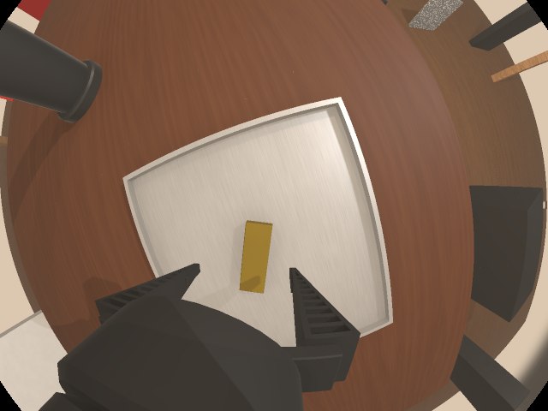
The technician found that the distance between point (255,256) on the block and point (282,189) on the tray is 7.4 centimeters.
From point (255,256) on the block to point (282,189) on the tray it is 7.4 centimeters.
